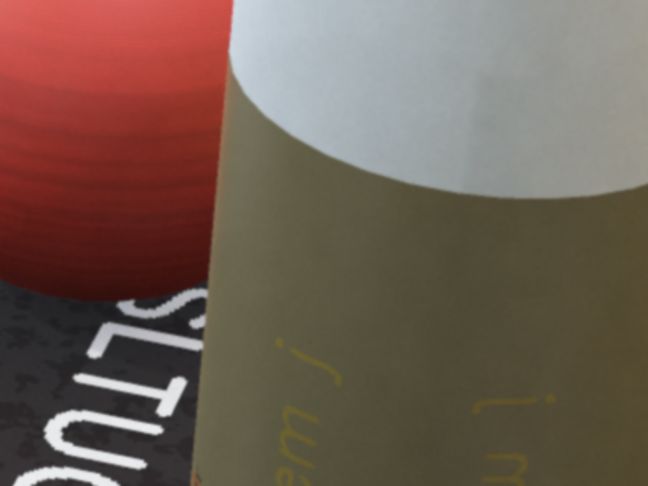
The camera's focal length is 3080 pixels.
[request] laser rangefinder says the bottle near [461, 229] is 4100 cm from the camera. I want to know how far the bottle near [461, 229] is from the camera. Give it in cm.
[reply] That 4100 cm doesn't fit this picture. I'd estimate 35 cm.
